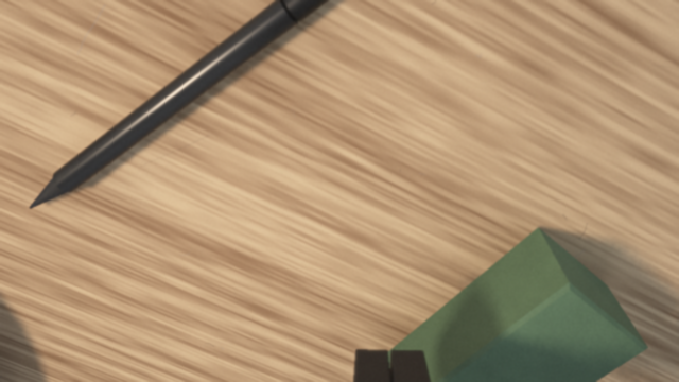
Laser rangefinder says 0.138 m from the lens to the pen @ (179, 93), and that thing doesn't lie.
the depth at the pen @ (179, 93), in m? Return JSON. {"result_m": 0.138}
